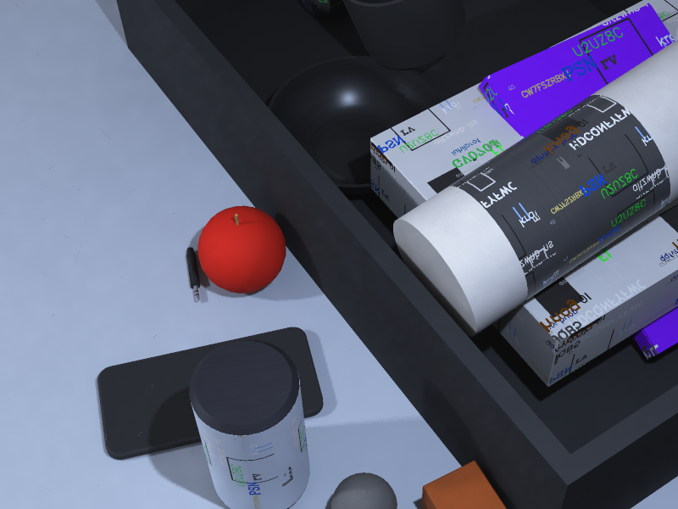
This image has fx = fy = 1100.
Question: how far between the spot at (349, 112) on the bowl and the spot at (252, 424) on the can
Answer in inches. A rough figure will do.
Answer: ~15 inches.

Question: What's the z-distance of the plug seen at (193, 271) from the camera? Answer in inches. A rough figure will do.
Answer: ~33 inches.

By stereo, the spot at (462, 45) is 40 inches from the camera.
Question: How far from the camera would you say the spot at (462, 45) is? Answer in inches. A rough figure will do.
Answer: 40 inches.

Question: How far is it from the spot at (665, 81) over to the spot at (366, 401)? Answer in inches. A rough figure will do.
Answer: ~12 inches.

